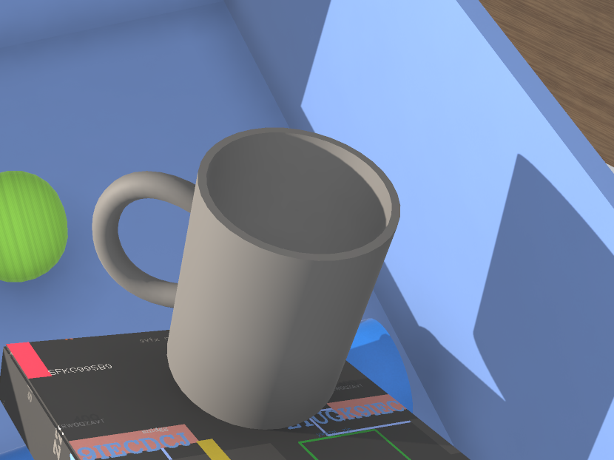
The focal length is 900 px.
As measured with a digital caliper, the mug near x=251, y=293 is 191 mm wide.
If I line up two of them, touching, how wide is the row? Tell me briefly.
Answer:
It works out to 382 mm.
